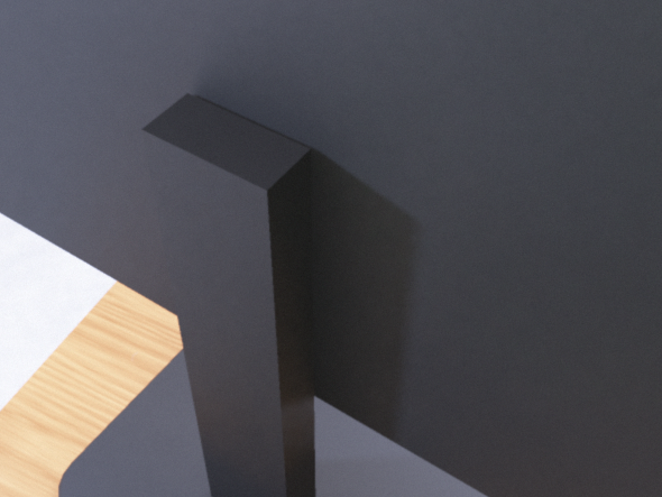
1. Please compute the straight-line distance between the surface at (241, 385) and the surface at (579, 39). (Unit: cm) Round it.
23 centimetres.
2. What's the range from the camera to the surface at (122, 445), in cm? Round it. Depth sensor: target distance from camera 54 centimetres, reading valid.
54 centimetres.
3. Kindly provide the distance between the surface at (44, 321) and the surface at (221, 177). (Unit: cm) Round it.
149 centimetres.
